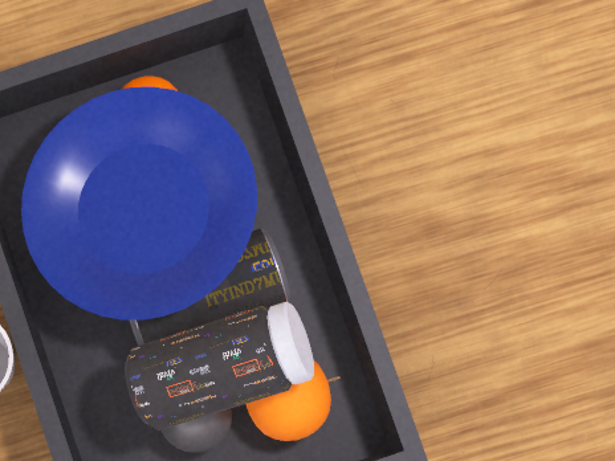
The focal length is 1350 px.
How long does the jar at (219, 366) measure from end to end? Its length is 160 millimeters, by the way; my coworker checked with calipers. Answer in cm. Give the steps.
Physical size ~ 16.0 cm (as stated)
So the length is 16.0 cm.
